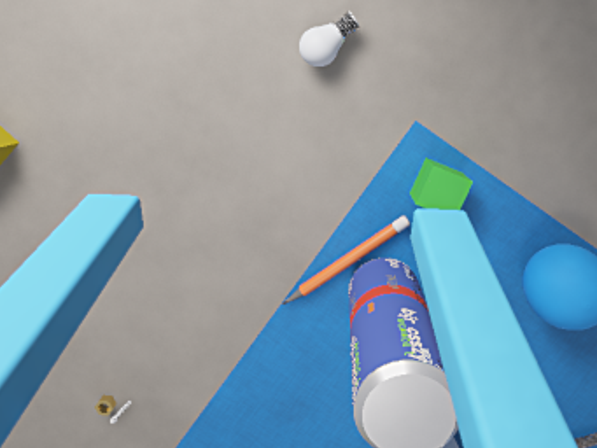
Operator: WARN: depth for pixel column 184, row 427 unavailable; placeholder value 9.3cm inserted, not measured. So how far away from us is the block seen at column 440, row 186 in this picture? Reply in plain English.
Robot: 31cm, roughly.
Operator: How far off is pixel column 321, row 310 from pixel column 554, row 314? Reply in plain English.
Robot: approx 16.2cm
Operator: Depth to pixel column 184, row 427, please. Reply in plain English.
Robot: The depth is 42.3cm.
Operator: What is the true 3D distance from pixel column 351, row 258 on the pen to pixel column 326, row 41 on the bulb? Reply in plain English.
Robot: Somewhere around 15.5cm.
